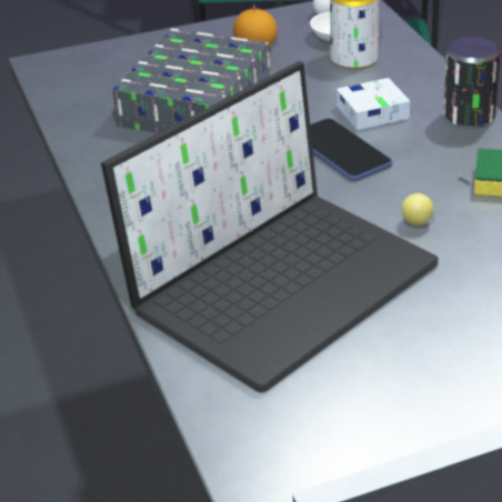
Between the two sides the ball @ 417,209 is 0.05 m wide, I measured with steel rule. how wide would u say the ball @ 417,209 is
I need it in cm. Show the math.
Real span ≈ 5.0 cm, as given
So the width is 5.0 cm.
